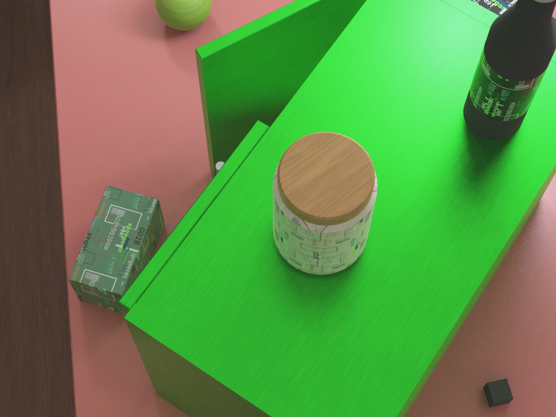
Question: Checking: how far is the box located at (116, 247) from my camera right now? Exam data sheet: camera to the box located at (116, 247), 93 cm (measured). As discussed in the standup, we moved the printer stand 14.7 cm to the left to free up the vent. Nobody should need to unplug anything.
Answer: Based on your figure, 93 cm.

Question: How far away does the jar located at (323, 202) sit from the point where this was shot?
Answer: Depth: 66.3 cm.

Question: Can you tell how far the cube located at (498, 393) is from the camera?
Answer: It's 91.9 cm away.

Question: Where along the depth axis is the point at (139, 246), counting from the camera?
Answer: 93 cm.

